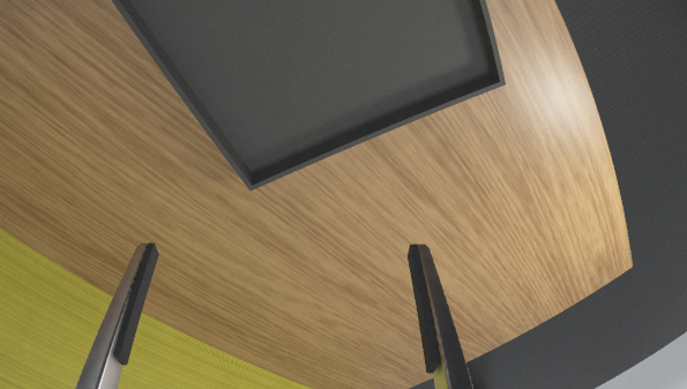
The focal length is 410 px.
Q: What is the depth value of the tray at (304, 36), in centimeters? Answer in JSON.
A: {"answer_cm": 36}
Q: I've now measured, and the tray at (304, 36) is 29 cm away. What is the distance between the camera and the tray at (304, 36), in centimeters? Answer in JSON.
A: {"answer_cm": 29}
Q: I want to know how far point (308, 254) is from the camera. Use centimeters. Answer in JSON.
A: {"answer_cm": 44}
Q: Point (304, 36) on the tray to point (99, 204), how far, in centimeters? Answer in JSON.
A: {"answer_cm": 26}
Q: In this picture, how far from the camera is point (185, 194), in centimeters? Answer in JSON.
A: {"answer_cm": 37}
